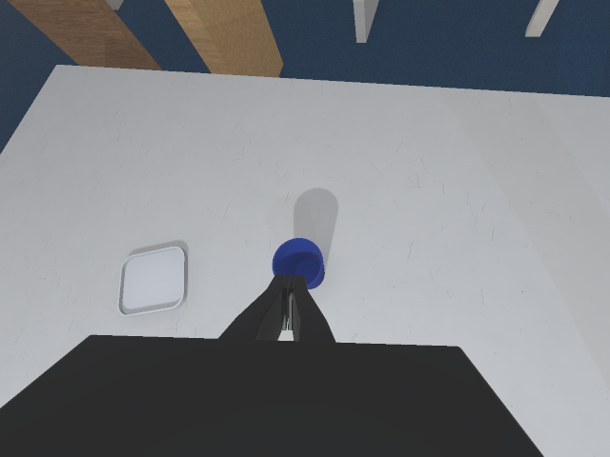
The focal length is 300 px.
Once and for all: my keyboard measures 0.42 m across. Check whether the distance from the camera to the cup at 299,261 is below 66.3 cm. Yes
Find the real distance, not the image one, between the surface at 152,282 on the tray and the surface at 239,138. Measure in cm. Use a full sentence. In the real scene, the surface at 152,282 on the tray and the surface at 239,138 are separated by 31.9 cm, point to point.
